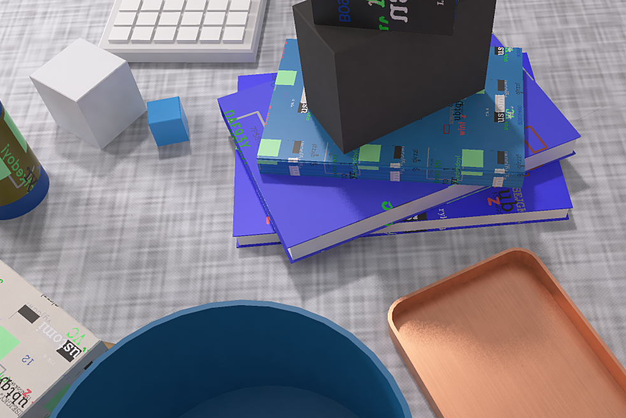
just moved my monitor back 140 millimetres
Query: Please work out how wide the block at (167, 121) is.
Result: It measures about 27 millimetres.
